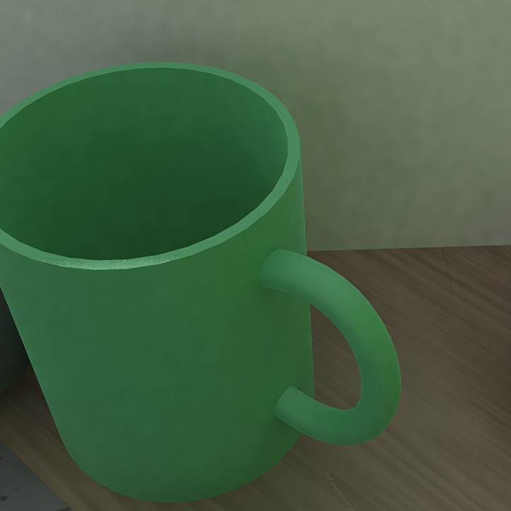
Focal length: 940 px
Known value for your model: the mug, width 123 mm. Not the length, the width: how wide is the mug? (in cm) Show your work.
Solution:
Actual size: about 12.3 cm (from the question)
So the width is 12.3 cm.
